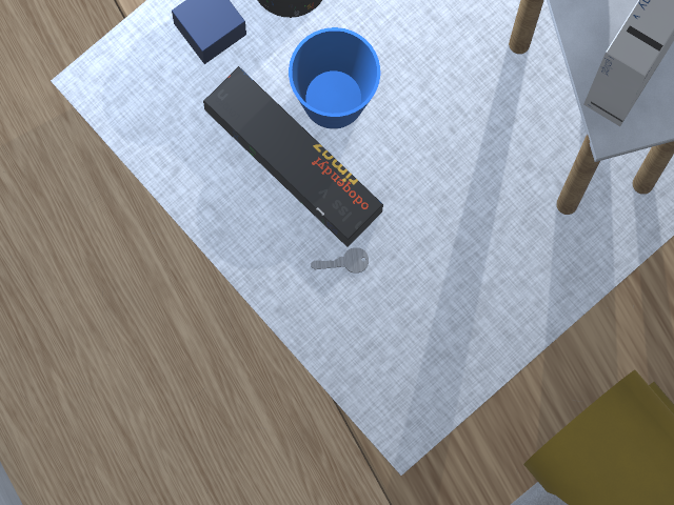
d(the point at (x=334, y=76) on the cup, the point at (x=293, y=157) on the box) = 0.1 m
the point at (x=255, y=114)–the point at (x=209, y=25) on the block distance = 0.09 m
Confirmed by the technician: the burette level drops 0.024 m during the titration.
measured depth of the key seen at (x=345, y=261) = 2.42 m
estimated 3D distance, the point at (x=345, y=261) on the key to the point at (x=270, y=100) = 0.16 m
